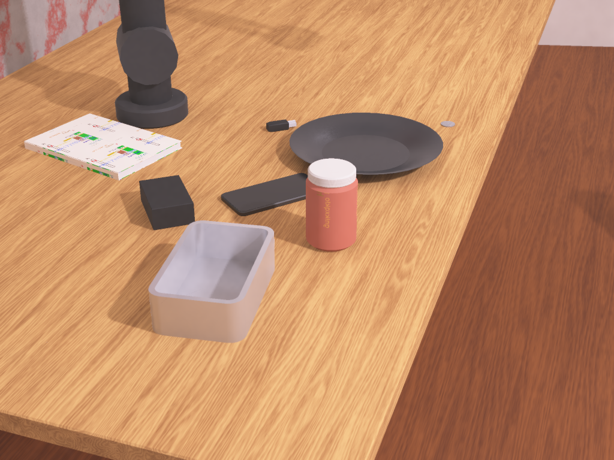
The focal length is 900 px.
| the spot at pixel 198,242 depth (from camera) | 1.197 meters. |
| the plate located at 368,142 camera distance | 1.539 meters. |
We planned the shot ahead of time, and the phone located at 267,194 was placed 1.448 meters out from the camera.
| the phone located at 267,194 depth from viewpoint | 1.448 meters. |
